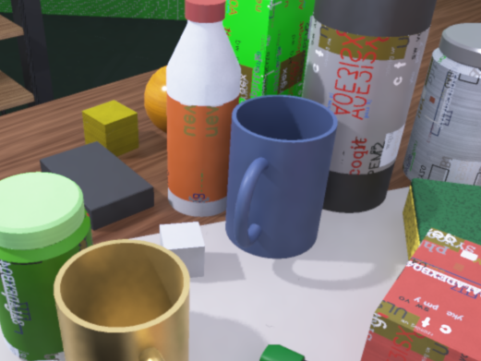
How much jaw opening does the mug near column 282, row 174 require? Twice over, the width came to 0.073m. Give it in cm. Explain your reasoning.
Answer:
True size = 7.3 cm (from the question)
There's nothing to calculate: the width is 7.3 cm.
